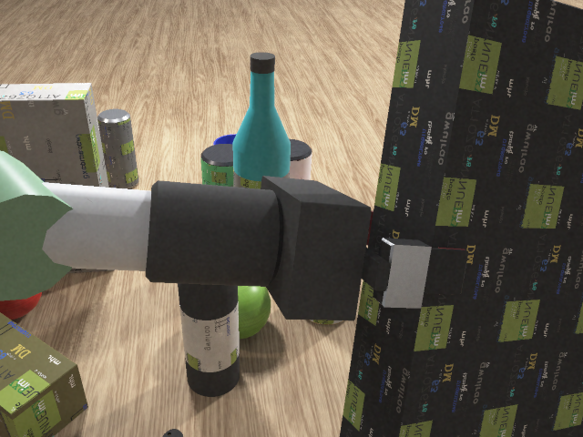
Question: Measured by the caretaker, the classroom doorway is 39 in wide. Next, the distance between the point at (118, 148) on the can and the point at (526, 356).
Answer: roughly 29.8 in

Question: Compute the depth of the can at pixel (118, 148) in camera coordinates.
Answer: roughly 36.1 in

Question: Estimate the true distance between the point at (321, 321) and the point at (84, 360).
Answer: roughly 11.3 in

